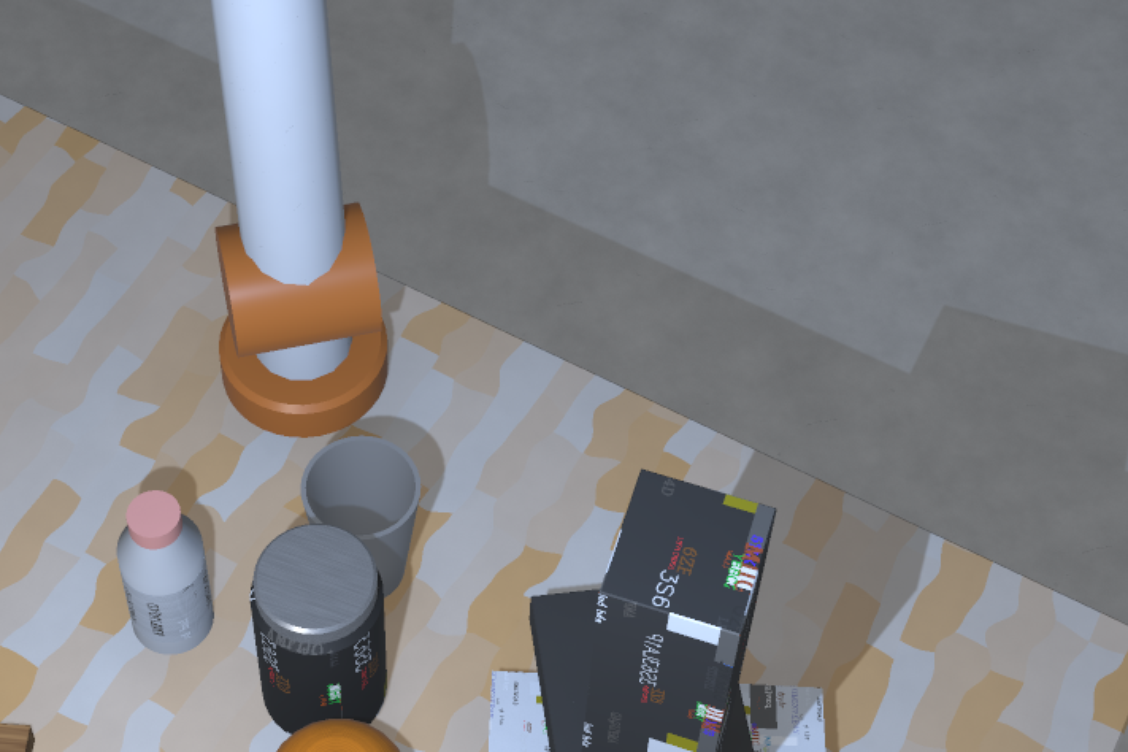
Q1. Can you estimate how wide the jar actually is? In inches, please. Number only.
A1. 3

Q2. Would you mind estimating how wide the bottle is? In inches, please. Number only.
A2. 2

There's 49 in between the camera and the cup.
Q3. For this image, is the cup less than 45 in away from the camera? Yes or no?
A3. no

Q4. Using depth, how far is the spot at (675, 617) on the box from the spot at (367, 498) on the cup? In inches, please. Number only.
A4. 13

